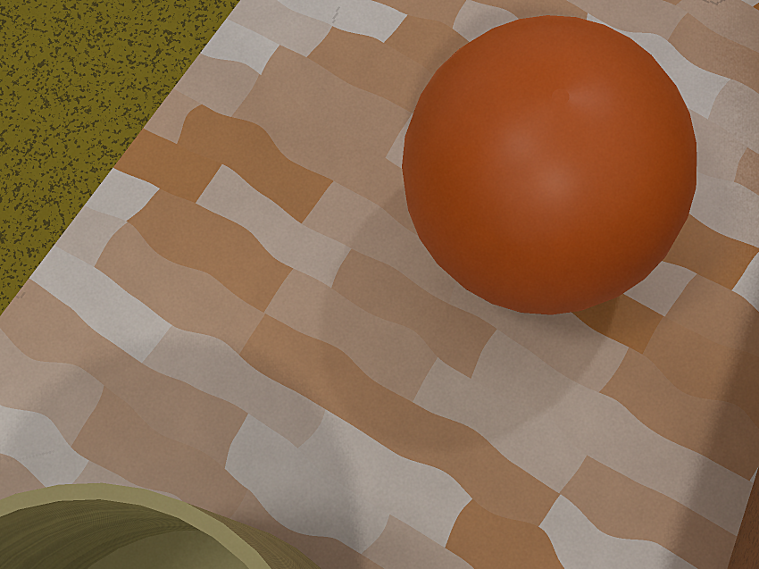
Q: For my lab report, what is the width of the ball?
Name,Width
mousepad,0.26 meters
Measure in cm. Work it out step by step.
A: Depth ≈ 22.8 cm
Edges: (405, 184), (696, 144)
Apparent size = sqrt((696 - 405)^2 + (184 - 144)^2) = 294 px
Focal length ≈ 990 px
Real size = depth * apparent size / focal length = 22.8 * 294 / 990 = 6.8 cm
